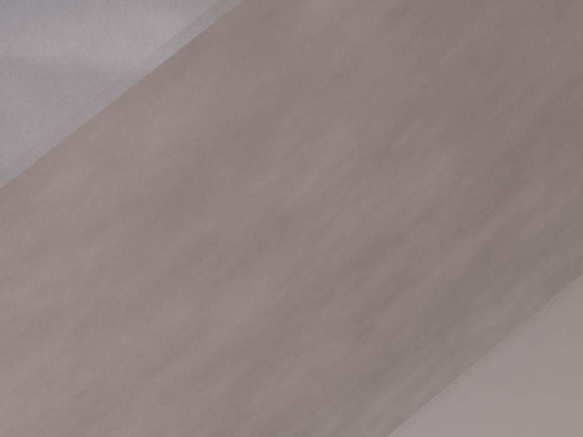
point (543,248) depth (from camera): 100.8 centimetres.
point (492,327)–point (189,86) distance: 57.7 centimetres.
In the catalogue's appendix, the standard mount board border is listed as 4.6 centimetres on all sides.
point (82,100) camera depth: 50.2 centimetres.
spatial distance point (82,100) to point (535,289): 61 centimetres.
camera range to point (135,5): 51 centimetres.
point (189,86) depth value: 52.8 centimetres.
